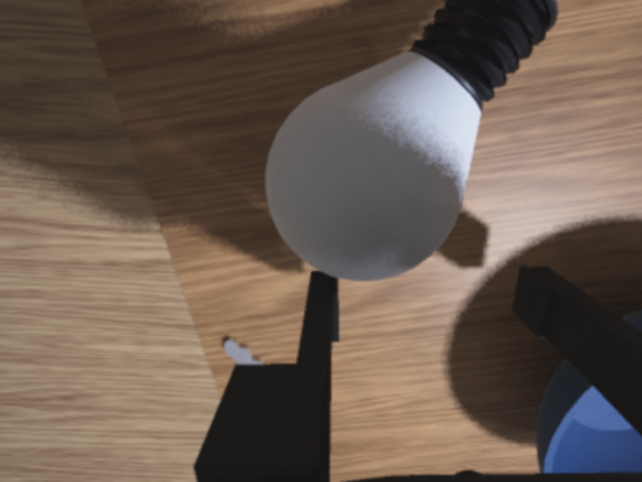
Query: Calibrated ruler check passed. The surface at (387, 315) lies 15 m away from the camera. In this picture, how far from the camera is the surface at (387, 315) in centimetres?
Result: About 15 cm, going by the photo. Is 15 m a typo?
